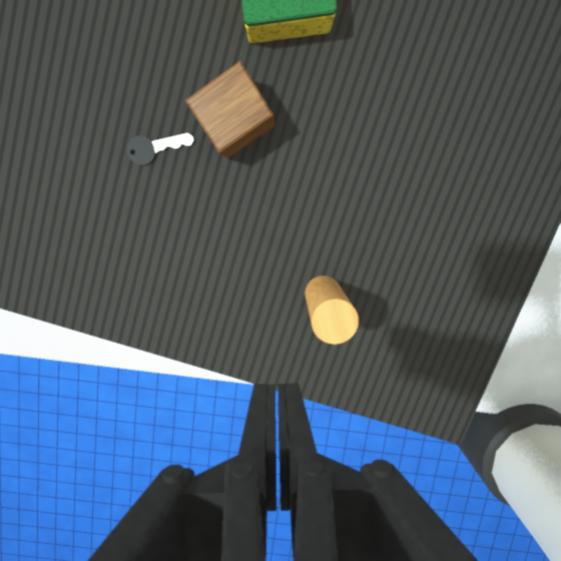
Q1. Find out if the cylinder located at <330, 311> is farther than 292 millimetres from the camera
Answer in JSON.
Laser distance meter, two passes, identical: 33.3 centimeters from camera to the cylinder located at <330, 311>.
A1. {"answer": true}

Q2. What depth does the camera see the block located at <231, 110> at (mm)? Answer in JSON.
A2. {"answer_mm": 348}

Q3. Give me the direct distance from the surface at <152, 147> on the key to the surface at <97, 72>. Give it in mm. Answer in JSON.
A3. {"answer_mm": 88}

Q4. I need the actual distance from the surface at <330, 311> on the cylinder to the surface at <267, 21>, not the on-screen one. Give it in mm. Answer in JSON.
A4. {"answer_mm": 253}

